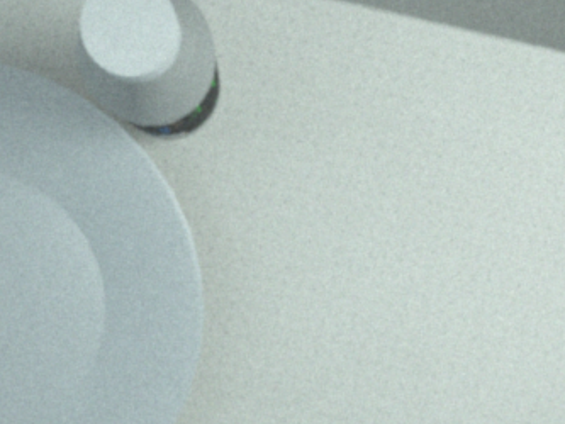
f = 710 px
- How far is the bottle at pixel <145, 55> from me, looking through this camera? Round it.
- Somewhere near 23 cm.
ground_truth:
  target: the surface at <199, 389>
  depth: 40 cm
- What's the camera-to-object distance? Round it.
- 40 cm, going by the figure you gave.
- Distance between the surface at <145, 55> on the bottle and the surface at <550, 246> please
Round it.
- It comes to 27 cm.
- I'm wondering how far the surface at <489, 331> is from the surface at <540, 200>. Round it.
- 8 cm
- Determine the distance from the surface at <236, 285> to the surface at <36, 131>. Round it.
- 14 cm
